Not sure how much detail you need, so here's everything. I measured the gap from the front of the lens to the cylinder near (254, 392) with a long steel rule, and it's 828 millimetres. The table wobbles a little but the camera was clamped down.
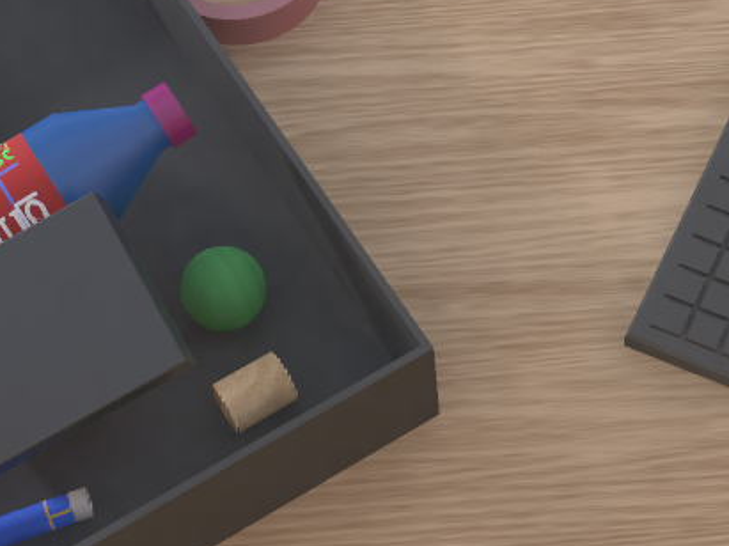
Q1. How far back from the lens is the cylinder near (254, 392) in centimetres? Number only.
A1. 82.8

